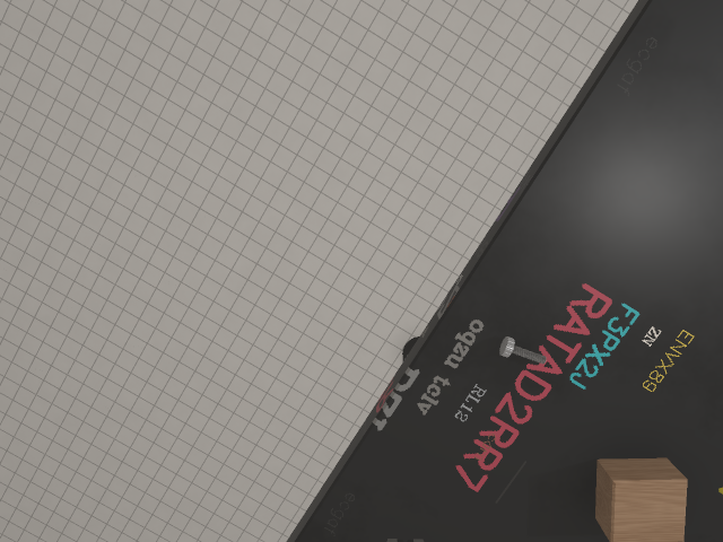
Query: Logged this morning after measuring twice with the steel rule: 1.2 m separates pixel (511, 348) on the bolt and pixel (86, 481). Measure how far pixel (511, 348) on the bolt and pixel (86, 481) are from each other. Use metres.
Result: 1.2 metres
